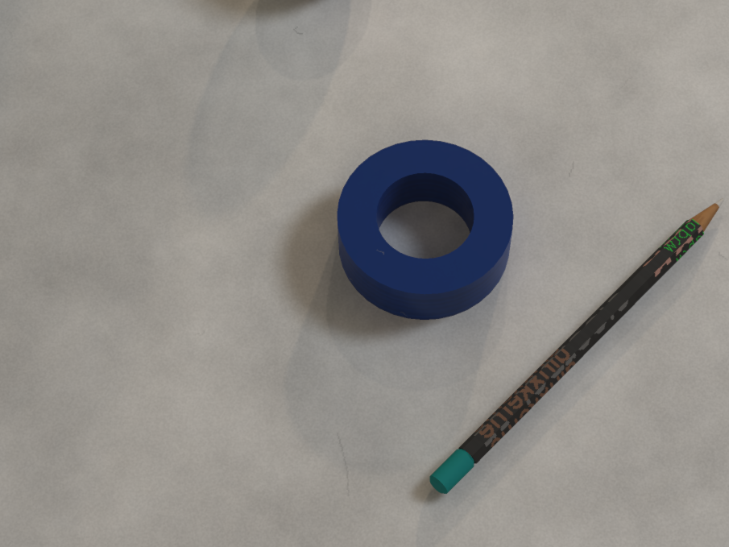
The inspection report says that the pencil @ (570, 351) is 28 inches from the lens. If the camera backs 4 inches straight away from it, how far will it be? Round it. 32 inches
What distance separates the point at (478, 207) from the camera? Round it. 29 inches
